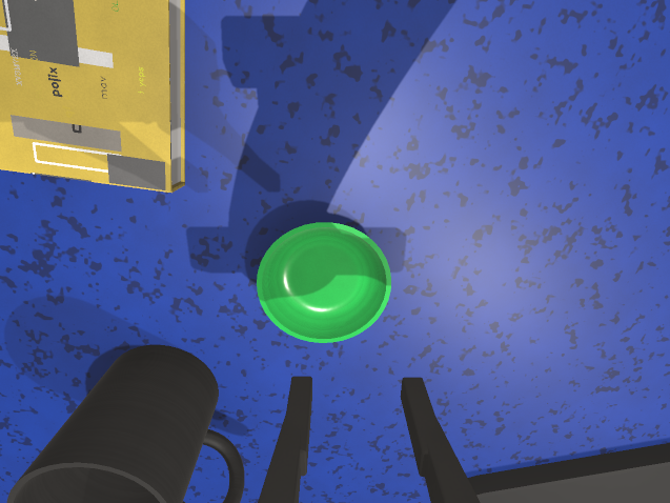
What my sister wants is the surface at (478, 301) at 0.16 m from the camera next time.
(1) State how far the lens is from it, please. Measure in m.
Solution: 0.246 meters
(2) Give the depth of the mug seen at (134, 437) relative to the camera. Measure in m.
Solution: 0.184 meters
